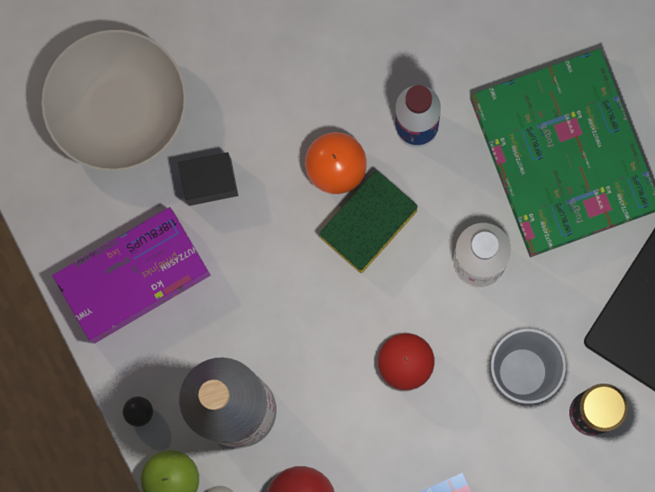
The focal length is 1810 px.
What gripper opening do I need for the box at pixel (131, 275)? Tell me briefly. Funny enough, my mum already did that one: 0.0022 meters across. 0.0022 meters can't be right. It looks like about 0.09 meters.
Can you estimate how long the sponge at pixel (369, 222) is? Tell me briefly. Approximately 0.1 meters.
